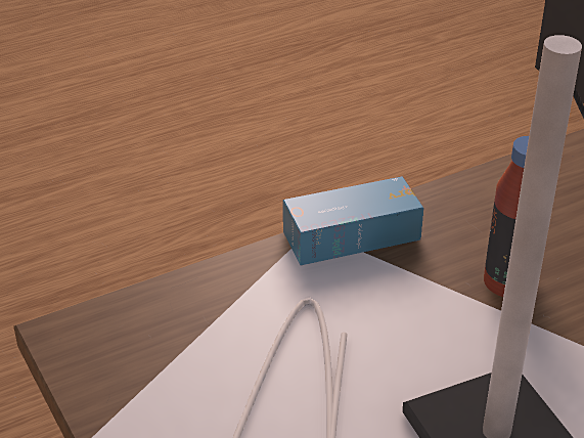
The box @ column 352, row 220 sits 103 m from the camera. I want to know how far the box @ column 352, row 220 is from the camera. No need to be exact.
Roughly 103 centimetres. The 103 m figure must have the wrong number or unit.
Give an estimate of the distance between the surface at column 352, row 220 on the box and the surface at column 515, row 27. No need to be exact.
232 centimetres.
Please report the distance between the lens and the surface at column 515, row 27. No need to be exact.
320 centimetres.
